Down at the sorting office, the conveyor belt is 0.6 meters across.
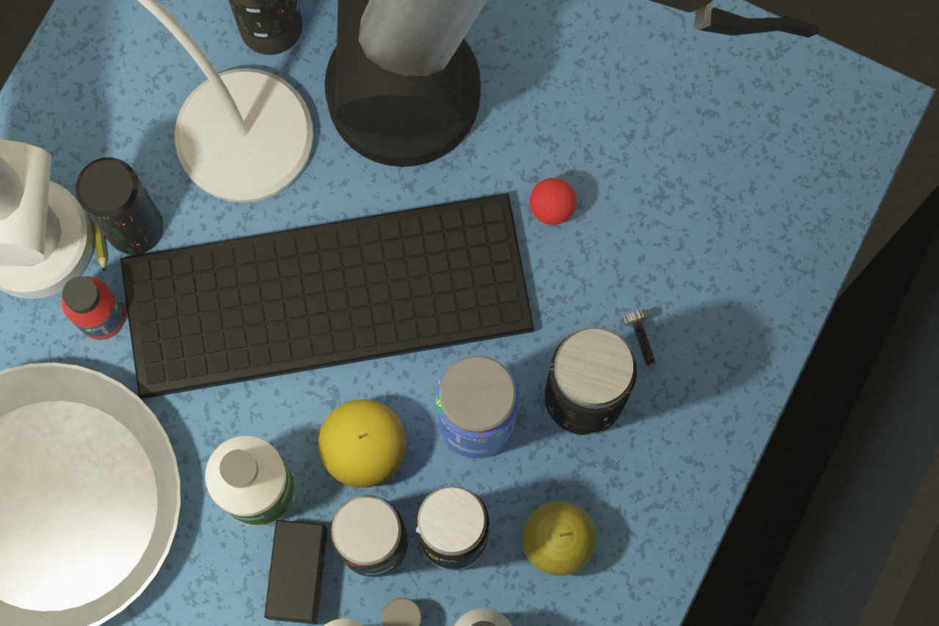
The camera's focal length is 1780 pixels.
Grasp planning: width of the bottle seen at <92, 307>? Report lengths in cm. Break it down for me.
Depth ~ 154.4 cm
Edges: (75, 324), (110, 289)
Size in pixels = sqrt((110 - 75)**2 + (324 - 289)**2) = 49 px
Real size = depth * size in pixels / focal length = 154.4 * 49 / 1780 = 4.3 cm
